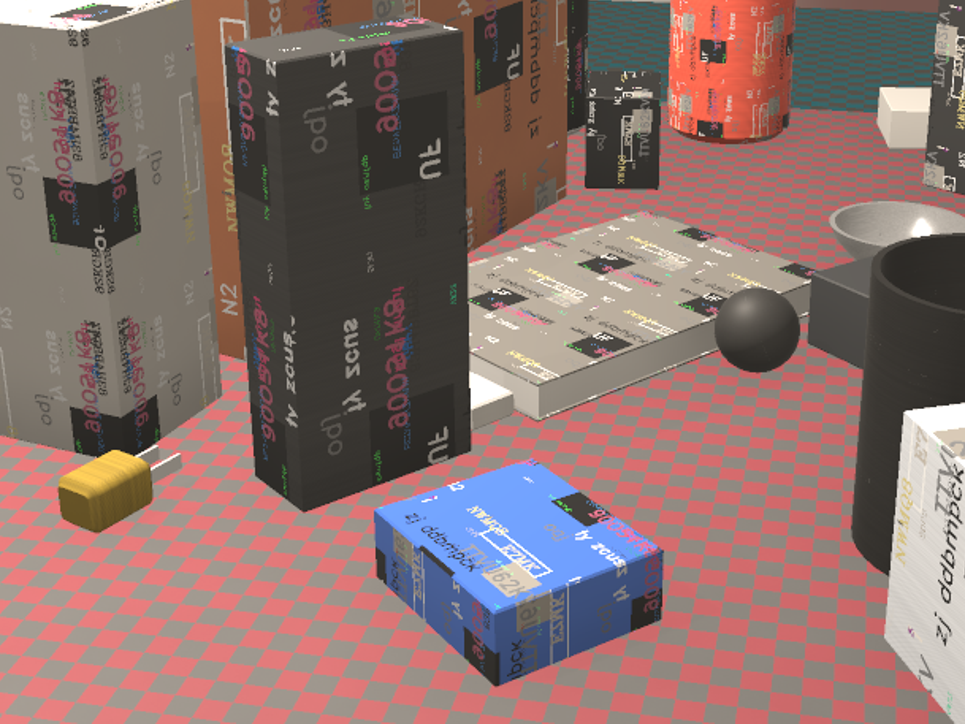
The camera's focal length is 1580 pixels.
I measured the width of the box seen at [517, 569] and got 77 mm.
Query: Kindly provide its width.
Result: 77 mm.
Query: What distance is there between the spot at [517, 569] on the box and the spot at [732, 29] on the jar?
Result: 588 mm.
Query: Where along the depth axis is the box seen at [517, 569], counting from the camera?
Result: 516 mm.
